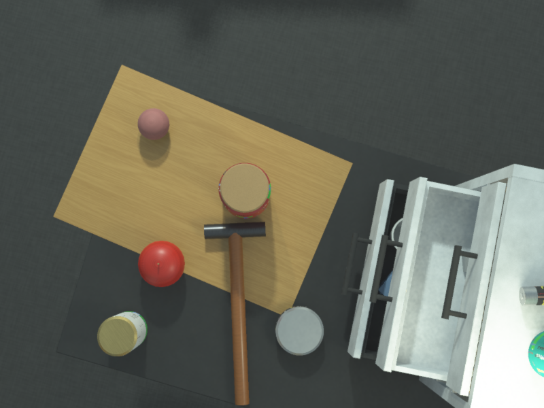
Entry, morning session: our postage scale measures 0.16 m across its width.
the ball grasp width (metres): 0.05
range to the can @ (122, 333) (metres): 1.26
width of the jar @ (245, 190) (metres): 0.09
